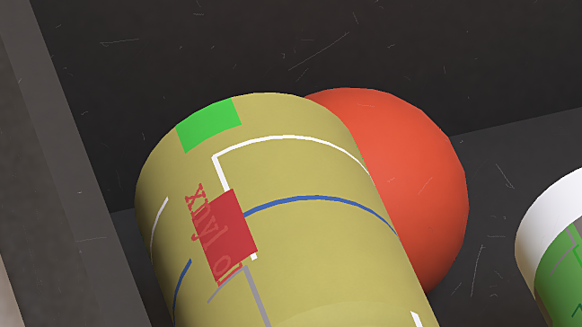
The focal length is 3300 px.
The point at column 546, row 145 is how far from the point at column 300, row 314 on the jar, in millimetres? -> 245 millimetres
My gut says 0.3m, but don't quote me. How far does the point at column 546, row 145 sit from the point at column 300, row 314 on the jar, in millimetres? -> 245 millimetres
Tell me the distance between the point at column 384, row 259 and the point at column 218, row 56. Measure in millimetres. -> 171 millimetres
